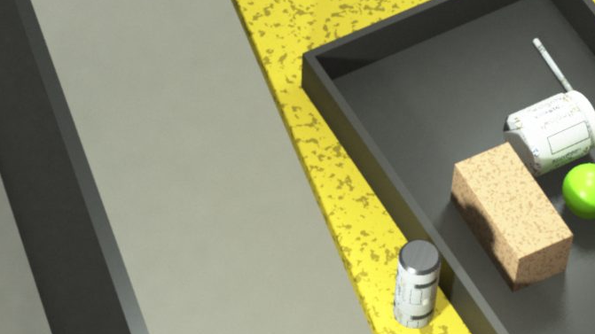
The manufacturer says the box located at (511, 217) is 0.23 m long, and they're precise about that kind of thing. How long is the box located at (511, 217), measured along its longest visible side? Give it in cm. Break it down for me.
True span = 23.0 cm (from the question)
No estimate is needed, so the answer is 23.0 cm.
